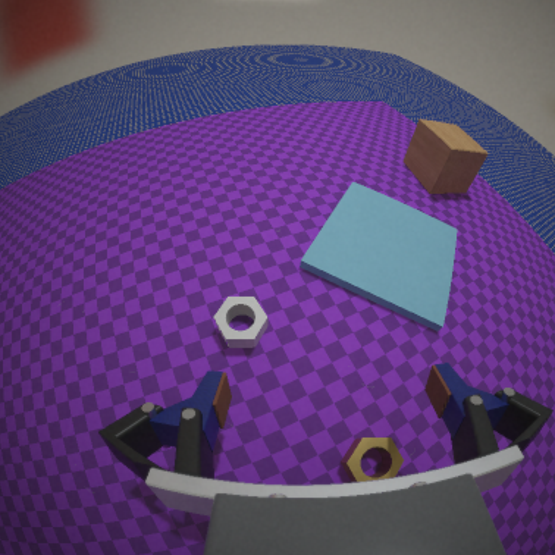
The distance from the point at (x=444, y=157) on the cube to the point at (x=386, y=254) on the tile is 12.2cm.
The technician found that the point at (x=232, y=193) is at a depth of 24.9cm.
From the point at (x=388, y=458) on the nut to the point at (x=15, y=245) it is 36.1cm.
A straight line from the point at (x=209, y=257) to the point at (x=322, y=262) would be 8.3cm long.
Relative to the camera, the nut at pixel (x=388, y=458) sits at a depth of 12.5cm.
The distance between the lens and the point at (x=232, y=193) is 24.9cm.
